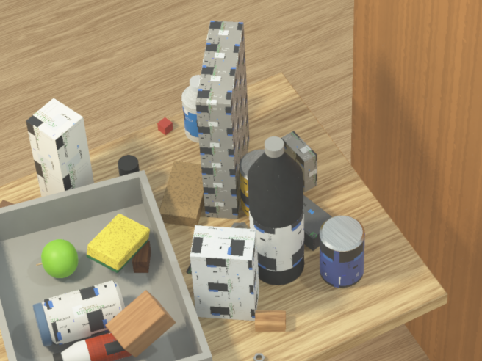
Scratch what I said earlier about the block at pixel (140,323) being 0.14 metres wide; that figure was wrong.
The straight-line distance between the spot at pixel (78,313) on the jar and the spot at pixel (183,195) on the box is 0.32 metres.
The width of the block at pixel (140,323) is 0.09 metres.
